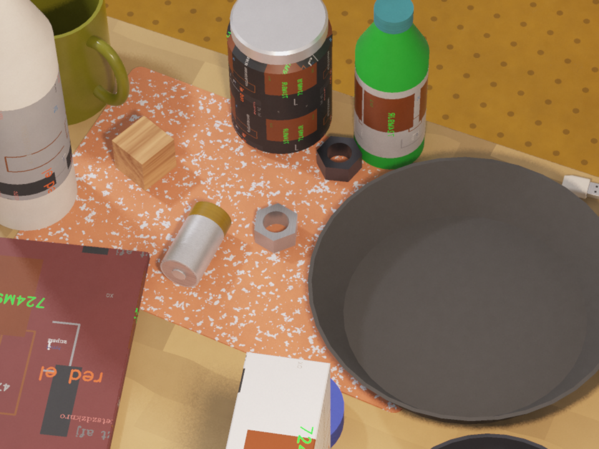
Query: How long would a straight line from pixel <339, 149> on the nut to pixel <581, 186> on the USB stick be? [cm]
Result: The direct distance between pixel <339, 149> on the nut and pixel <581, 186> on the USB stick works out to 20 centimetres.
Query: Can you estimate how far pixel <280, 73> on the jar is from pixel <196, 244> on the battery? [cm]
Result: The Euclidean distance from pixel <196, 244> on the battery to pixel <280, 73> on the jar measures 15 centimetres.
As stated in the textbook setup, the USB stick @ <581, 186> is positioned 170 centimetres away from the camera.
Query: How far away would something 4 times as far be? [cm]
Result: That would be 680 centimetres.
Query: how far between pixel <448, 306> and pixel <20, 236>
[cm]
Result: A straight line from pixel <448, 306> to pixel <20, 236> would be 34 centimetres long.
